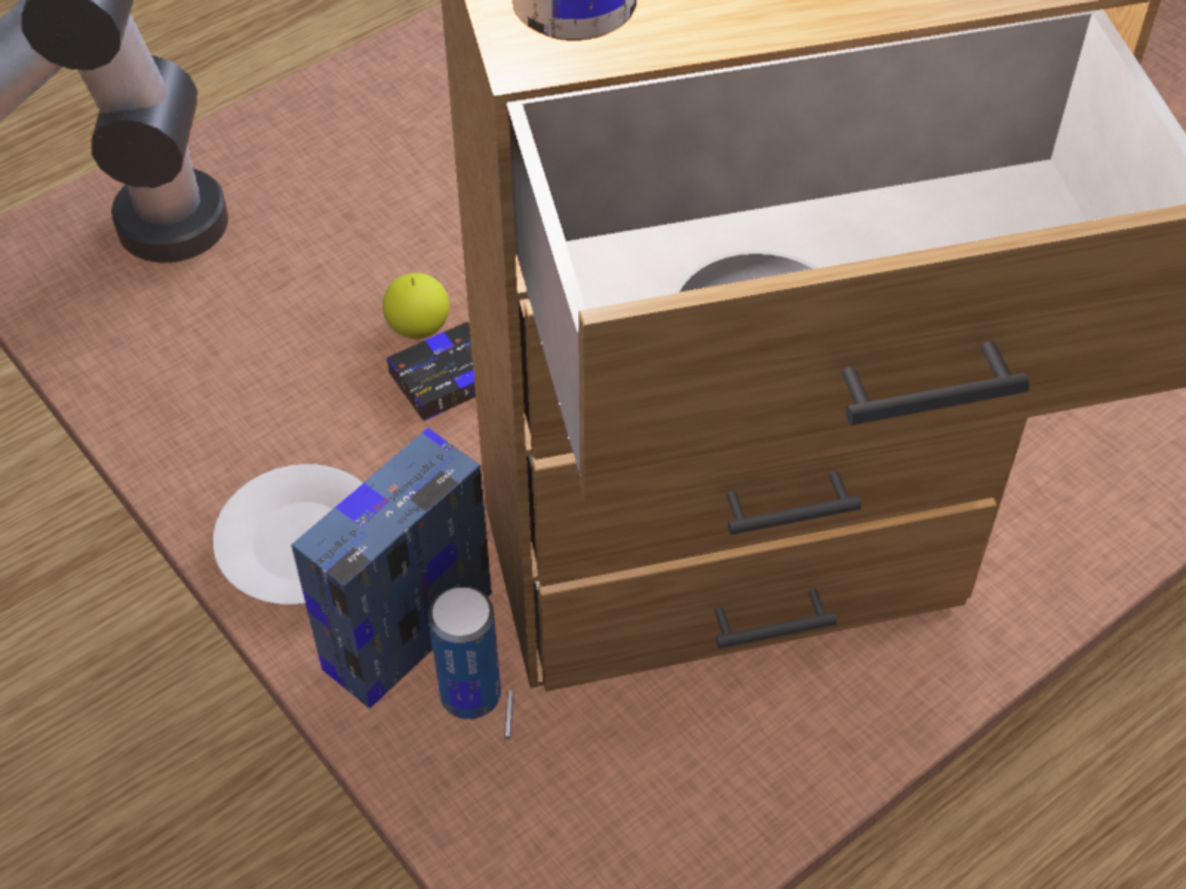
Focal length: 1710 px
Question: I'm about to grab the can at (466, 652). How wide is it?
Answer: 0.05m

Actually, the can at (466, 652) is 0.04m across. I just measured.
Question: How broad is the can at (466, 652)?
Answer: 0.04m

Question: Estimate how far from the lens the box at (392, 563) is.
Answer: 1.05m

